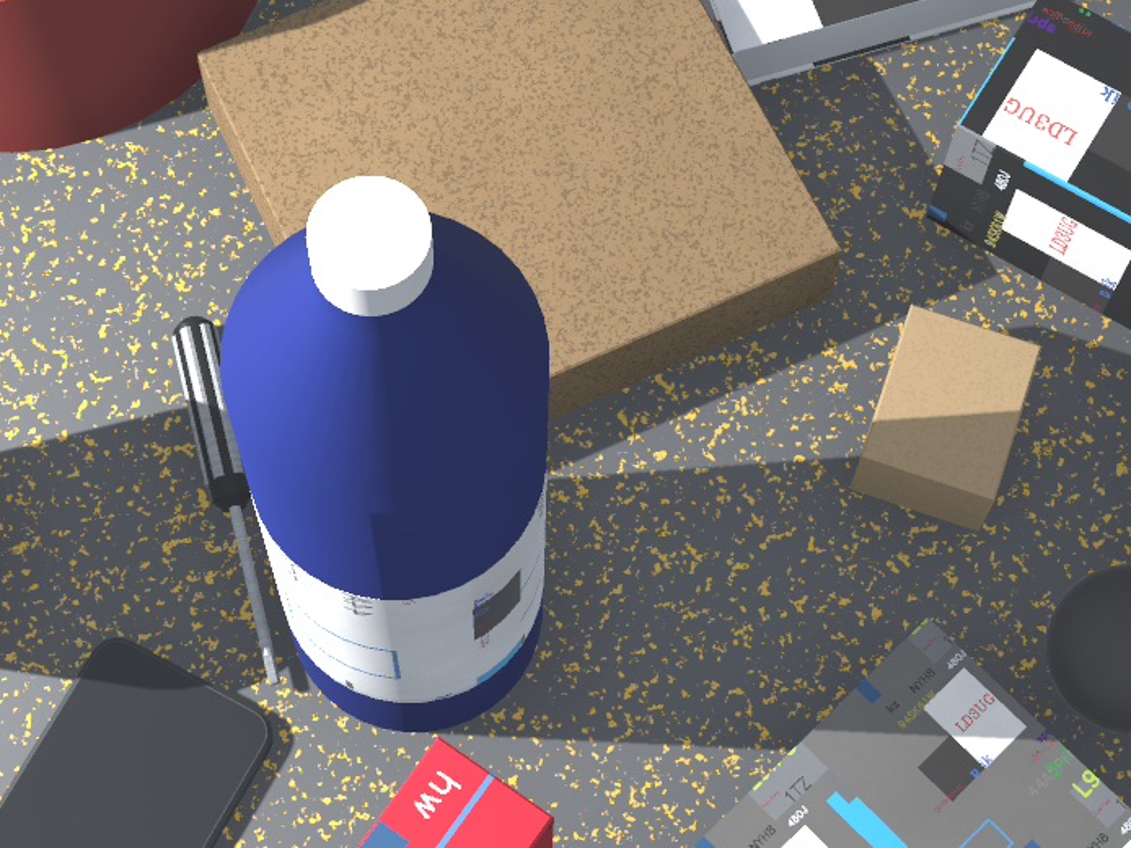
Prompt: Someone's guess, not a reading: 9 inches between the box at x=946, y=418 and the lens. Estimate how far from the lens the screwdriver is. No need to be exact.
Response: 36 inches.

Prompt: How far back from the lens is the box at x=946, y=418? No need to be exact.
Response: 35 inches.

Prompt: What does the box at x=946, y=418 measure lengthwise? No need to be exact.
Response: 3 inches.

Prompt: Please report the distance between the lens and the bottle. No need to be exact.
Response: 26 inches.

